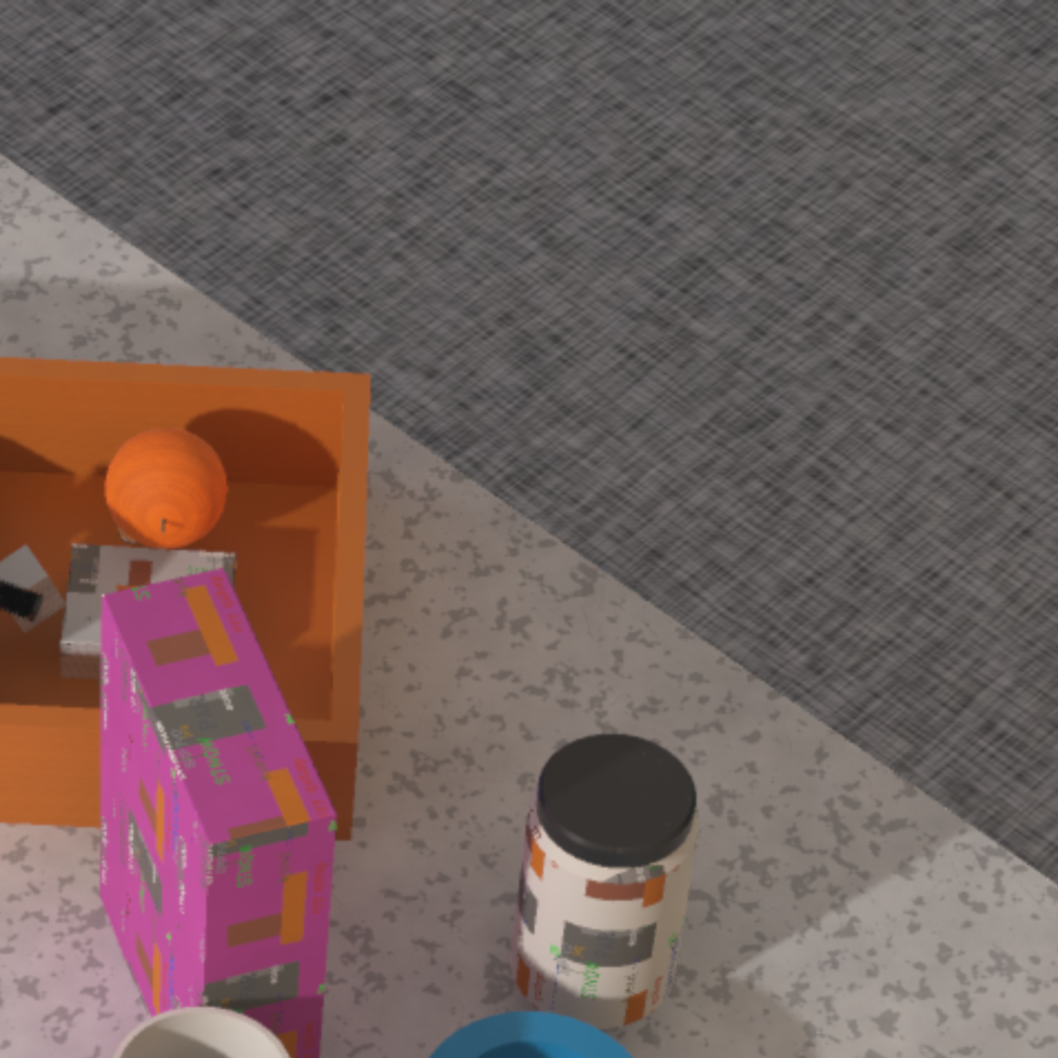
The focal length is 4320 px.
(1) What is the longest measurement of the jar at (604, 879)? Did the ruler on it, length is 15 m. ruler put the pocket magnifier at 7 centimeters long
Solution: 15 m can't be right. It looks like about 15 centimeters.
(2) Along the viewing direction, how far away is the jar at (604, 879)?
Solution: 201 centimeters
